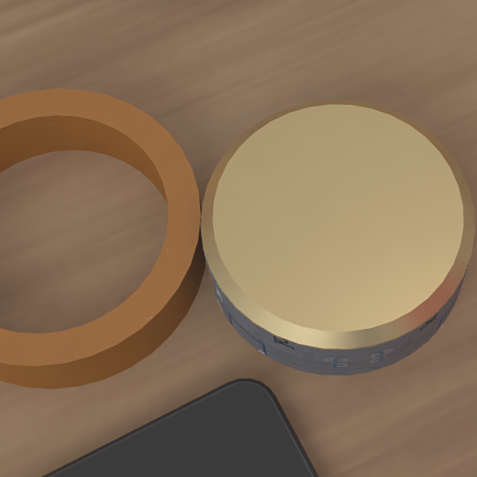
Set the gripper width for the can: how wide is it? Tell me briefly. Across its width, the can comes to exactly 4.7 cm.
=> No need to estimate: it's 4.7 cm.
